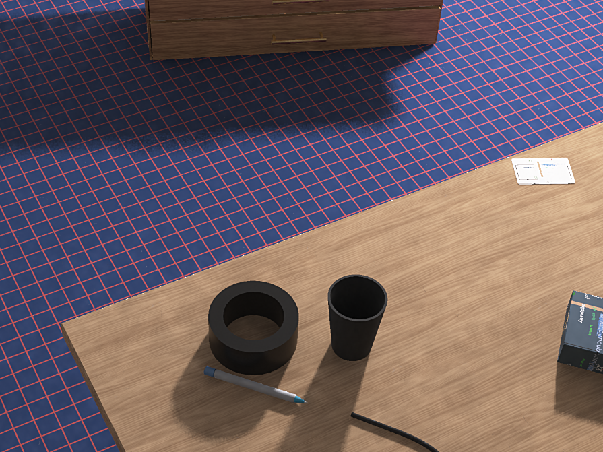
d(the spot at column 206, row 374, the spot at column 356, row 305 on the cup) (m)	0.21
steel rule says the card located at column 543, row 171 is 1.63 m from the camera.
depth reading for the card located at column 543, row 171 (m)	1.63
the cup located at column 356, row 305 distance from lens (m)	1.38
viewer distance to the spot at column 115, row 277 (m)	2.45
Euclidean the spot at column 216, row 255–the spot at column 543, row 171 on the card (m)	1.05
